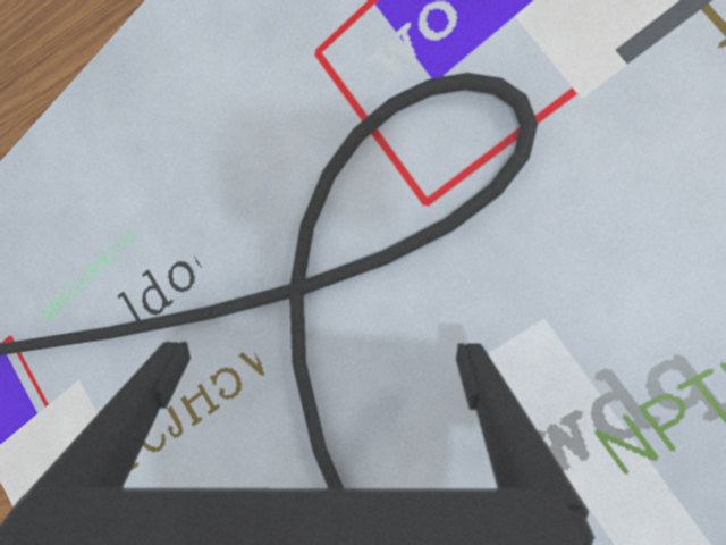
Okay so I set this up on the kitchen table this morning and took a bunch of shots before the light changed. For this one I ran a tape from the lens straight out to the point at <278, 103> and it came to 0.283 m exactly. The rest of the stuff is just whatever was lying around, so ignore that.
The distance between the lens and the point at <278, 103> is 0.283 m.
